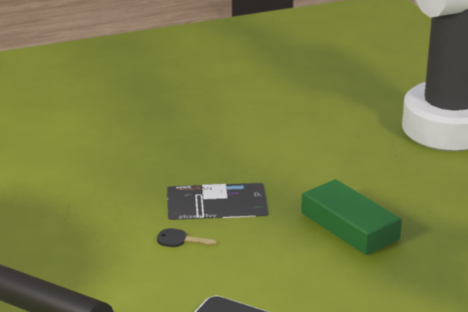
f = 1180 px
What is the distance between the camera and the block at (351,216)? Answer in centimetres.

96.8

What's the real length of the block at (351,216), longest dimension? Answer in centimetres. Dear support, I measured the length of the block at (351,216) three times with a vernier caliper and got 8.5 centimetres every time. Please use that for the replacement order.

8.5

